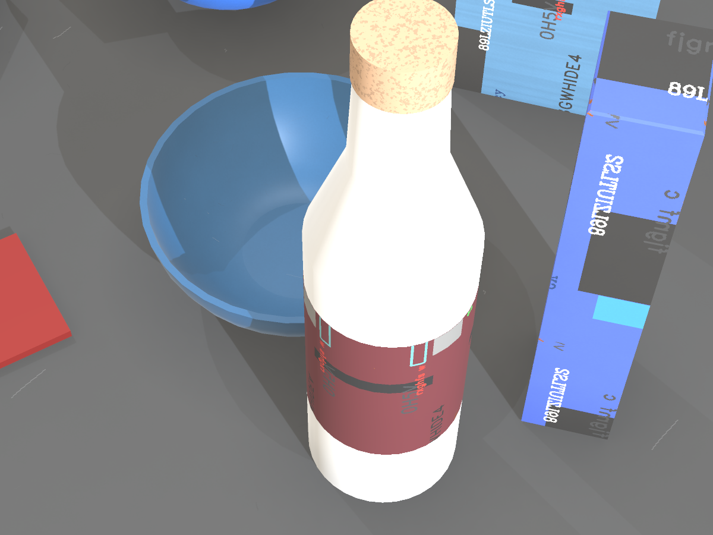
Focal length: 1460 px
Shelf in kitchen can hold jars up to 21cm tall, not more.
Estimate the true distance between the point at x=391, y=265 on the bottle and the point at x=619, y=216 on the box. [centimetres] 8
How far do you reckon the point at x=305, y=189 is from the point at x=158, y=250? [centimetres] 9.5
